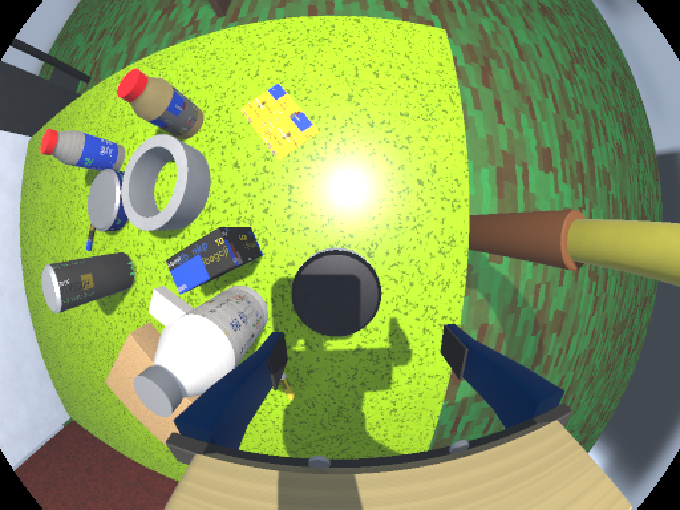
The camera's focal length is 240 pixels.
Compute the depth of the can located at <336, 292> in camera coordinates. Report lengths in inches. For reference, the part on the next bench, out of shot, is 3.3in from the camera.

8.6in

